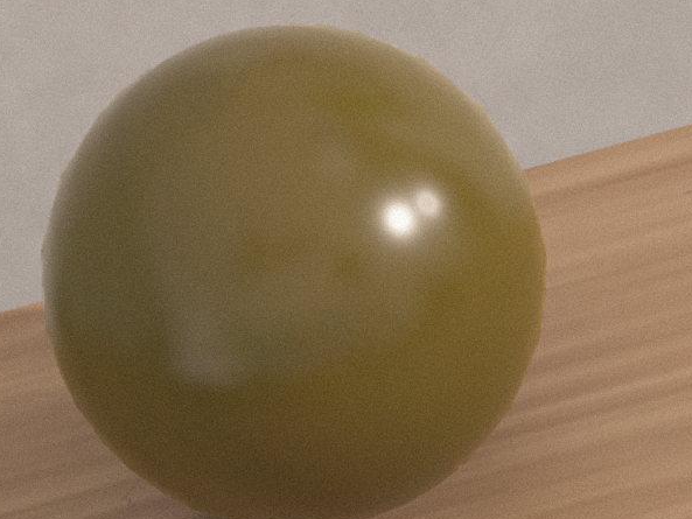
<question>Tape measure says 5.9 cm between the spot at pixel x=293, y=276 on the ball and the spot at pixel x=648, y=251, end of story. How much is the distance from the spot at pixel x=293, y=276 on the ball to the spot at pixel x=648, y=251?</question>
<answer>5.9 cm.</answer>
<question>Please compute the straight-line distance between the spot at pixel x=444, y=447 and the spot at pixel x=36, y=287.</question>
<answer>31.4 cm.</answer>
